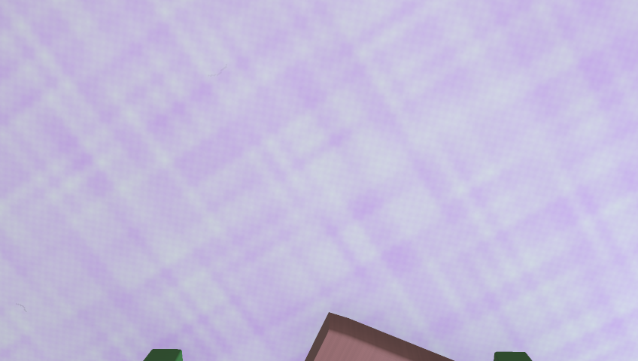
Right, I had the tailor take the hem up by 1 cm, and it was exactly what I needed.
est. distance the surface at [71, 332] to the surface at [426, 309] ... 11 cm
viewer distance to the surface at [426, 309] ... 14 cm
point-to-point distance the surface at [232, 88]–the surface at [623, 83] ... 10 cm
